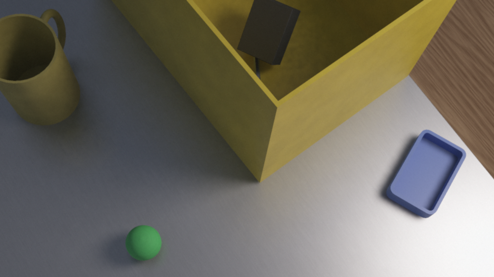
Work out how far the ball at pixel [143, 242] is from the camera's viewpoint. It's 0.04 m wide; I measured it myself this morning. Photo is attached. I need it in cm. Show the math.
Actual span ≈ 4.0 cm (given)
Endpoints: (125, 242), (161, 242)
Span in the image = 161 − 125 = 36 px
Focal length ≈ 580 px
Distance from the camera = focal length × actual span ÷ span in the image = 580 × 4.0 ÷ 36 = 64.4 cm
